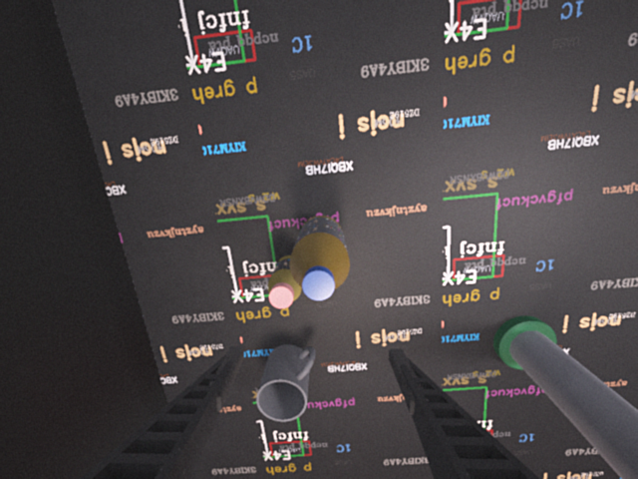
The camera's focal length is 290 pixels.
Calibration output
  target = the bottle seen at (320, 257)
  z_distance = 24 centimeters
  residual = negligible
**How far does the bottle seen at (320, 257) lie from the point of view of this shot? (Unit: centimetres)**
24 centimeters.

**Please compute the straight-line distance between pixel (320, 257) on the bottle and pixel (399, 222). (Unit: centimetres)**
15.7 centimeters.

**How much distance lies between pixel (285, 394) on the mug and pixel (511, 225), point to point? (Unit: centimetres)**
36.5 centimeters.

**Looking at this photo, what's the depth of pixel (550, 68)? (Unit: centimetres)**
31 centimeters.

